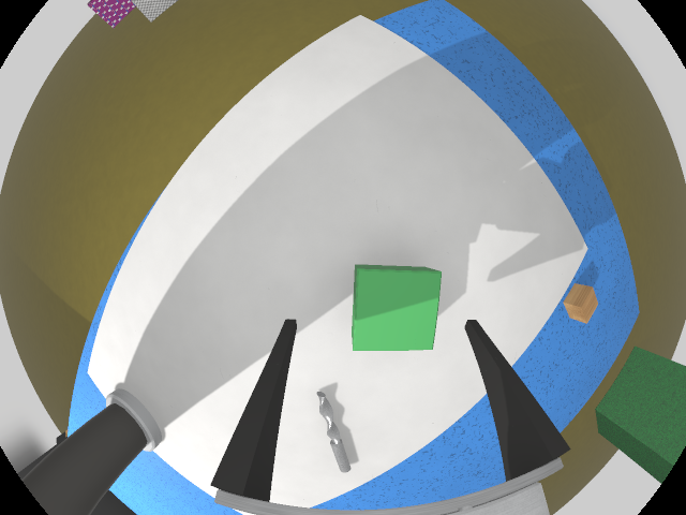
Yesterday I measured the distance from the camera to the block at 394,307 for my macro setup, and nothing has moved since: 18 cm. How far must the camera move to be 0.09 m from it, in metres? 0.09
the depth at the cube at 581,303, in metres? 0.196
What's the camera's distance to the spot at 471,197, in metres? 0.218
